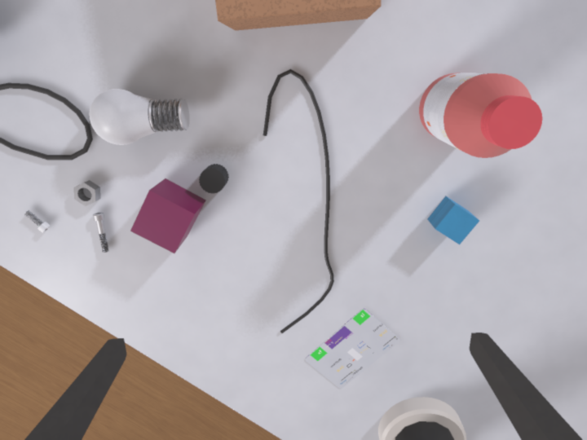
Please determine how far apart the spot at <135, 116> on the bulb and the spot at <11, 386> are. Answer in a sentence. The spot at <135, 116> on the bulb and the spot at <11, 386> are 1.729 meters apart.
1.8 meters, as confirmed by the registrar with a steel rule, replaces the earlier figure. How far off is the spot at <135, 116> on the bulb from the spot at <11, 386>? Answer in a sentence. A straight line from the spot at <135, 116> on the bulb to the spot at <11, 386> would be 1.8 meters long.
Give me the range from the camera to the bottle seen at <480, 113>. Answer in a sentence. The camera is separated from the bottle seen at <480, 113> by 0.271 meters.
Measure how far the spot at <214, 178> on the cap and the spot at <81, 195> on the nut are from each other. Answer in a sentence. Between the spot at <214, 178> on the cap and the spot at <81, 195> on the nut, the distance is 0.133 meters.
